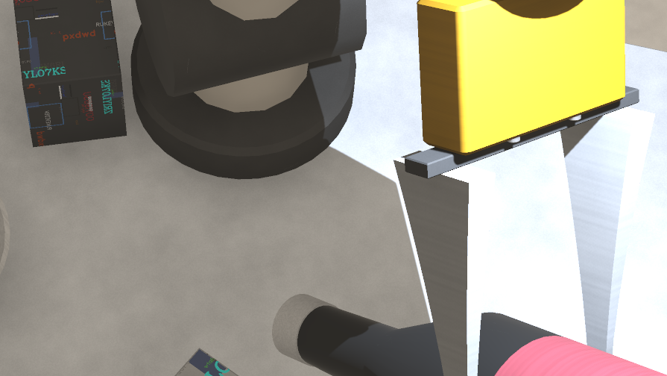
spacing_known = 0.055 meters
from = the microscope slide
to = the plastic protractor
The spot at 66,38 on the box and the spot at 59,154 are 0.081 meters apart.
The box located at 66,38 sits 1.168 meters from the camera.
